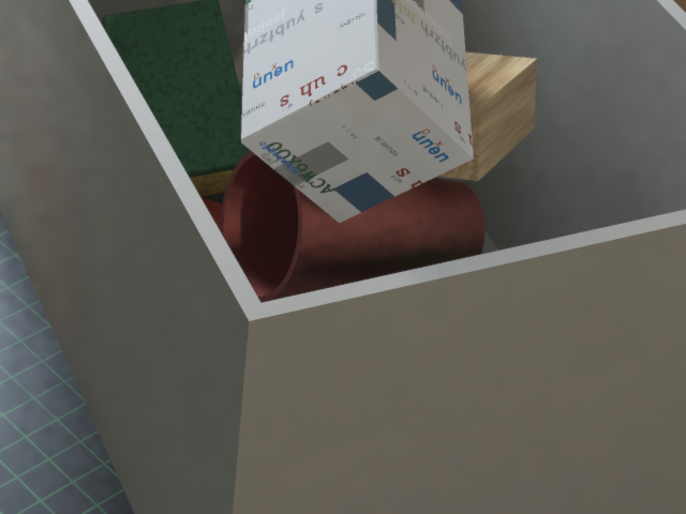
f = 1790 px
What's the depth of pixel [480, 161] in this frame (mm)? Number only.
808
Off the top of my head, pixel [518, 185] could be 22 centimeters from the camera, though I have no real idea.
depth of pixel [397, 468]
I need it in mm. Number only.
711
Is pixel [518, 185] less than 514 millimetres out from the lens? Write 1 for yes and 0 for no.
0
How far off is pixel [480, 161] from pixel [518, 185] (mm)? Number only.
161
